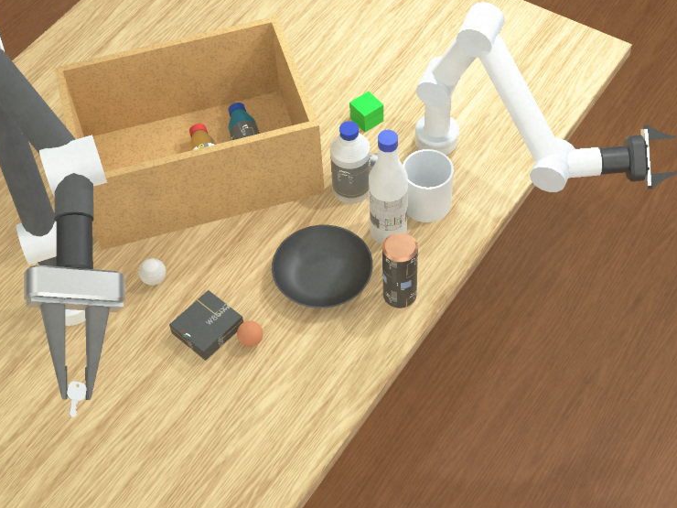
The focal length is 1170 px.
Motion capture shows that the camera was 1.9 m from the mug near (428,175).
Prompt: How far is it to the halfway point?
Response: 0.95 m

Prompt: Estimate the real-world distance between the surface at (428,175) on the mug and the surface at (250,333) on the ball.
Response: Approx. 0.41 m

